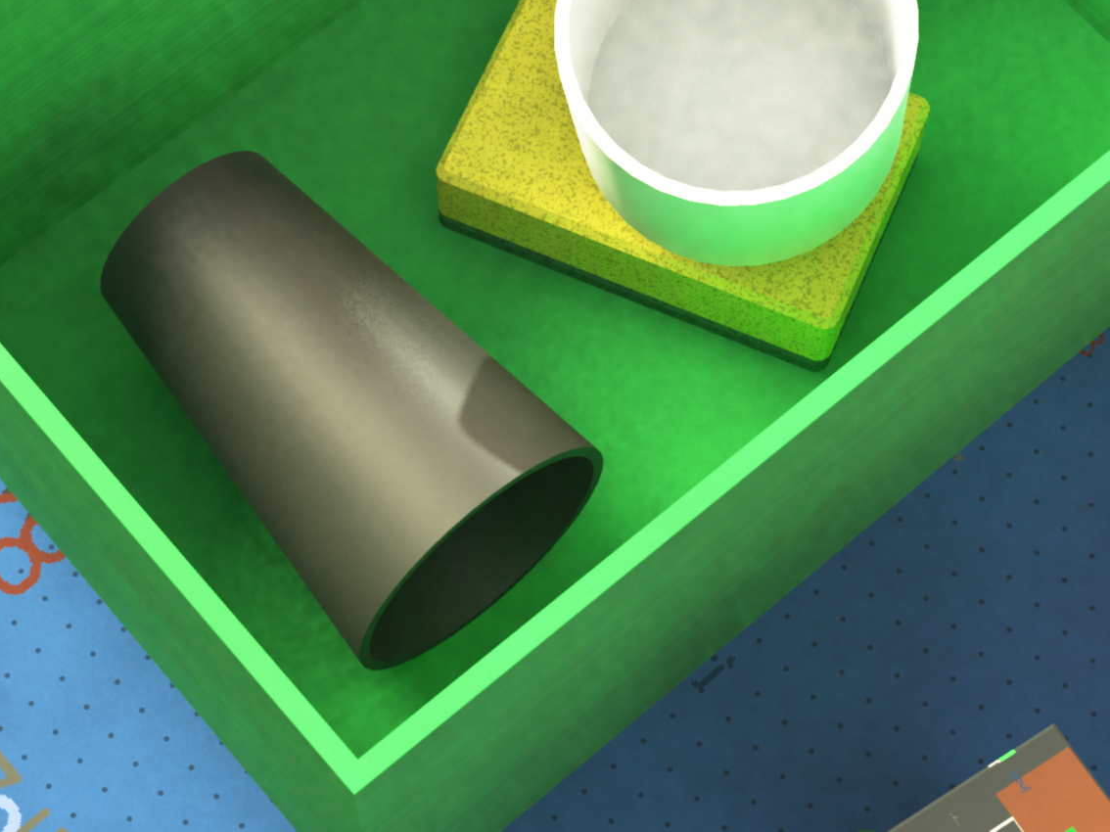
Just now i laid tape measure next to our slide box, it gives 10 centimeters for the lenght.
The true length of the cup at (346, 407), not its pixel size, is 12.7 centimeters.
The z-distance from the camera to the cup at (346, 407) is 68 centimeters.
